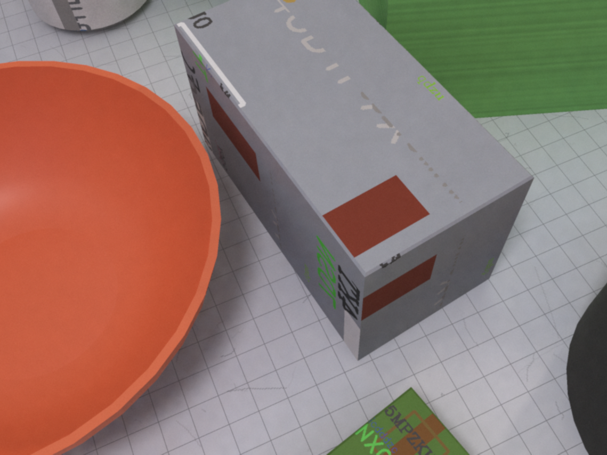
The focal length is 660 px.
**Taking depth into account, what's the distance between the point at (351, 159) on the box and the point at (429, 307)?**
7.2 cm.

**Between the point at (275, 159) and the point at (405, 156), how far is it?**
4.2 cm.

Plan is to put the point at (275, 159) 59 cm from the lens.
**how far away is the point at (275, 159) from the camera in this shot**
21.2 cm.

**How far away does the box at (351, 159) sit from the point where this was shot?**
21 cm.

